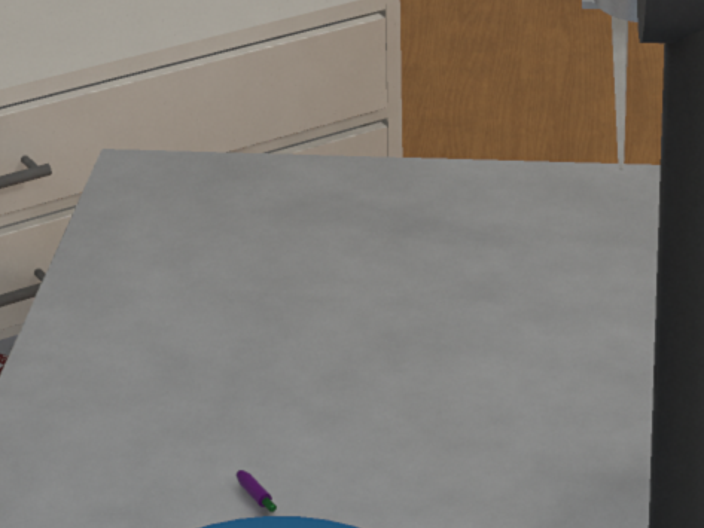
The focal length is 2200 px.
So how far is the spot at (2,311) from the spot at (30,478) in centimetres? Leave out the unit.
65
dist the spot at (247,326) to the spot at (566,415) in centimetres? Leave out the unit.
25
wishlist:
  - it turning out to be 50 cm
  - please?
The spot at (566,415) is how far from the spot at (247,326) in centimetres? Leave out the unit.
25
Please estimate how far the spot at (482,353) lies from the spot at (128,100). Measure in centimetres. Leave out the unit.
61
